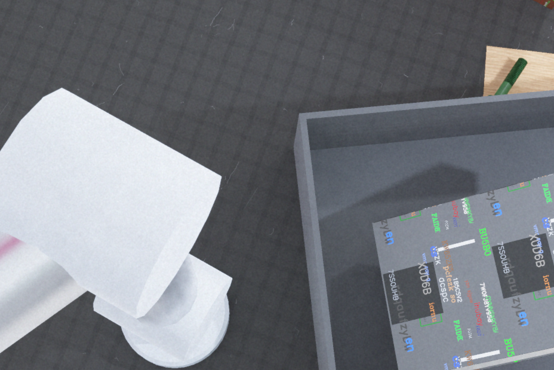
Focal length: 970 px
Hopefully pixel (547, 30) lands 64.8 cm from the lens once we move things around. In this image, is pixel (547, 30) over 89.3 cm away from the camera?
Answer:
yep
